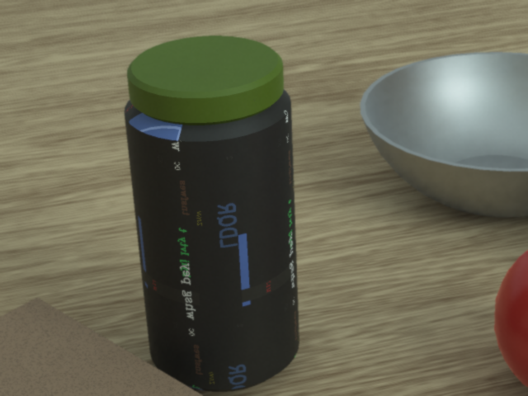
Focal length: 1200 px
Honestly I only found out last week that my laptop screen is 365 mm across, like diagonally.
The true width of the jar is 70 mm.
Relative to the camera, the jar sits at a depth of 508 mm.
